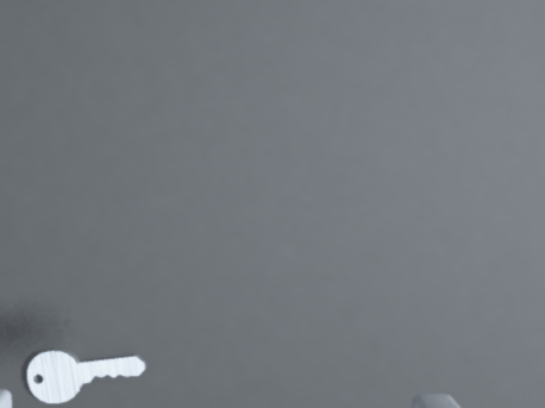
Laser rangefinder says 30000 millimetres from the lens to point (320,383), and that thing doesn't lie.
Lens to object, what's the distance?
I think there's been a mix-up: it looks like 216 millimetres, not 30000 millimetres.

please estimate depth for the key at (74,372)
211 millimetres or so.

